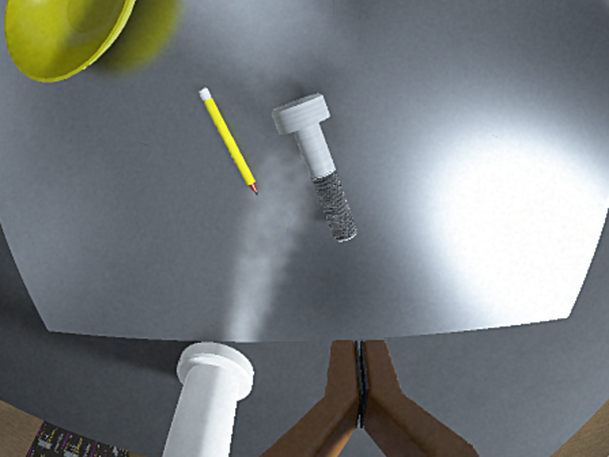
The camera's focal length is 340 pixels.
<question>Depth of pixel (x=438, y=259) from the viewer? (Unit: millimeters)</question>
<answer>298 millimetres or so.</answer>
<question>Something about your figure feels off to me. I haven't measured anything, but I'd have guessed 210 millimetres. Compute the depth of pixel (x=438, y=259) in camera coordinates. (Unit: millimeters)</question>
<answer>Close to 298 millimetres.</answer>
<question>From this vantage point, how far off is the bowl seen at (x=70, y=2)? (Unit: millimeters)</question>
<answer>Roughly 193 millimetres from the viewpoint.</answer>
